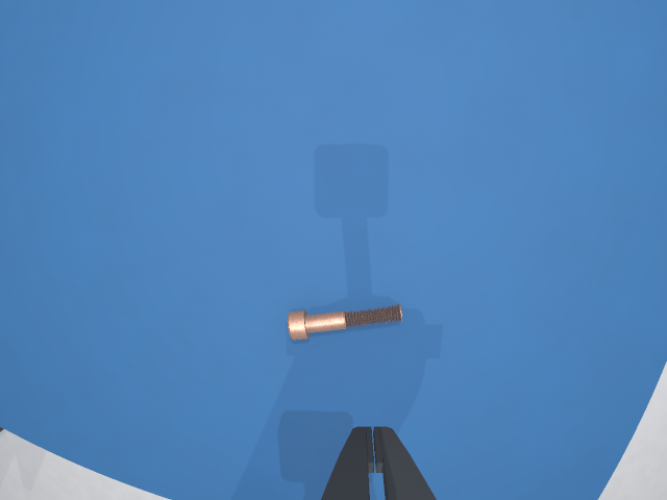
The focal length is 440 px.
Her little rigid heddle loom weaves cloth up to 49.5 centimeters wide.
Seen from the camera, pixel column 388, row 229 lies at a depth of 27.8 centimeters.
